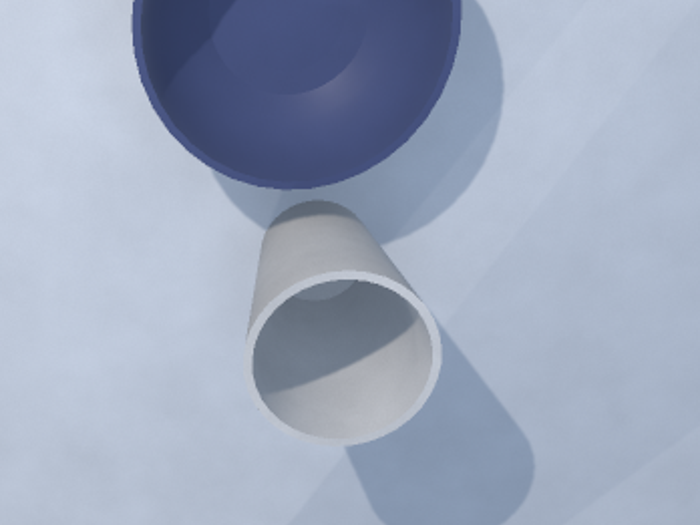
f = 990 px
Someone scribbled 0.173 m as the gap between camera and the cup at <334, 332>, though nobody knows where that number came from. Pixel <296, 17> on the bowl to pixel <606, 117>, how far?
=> ~0.129 m
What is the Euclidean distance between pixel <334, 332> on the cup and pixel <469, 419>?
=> ~0.096 m
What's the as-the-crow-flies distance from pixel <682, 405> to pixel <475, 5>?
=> ~0.207 m
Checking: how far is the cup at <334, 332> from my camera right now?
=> ~0.399 m
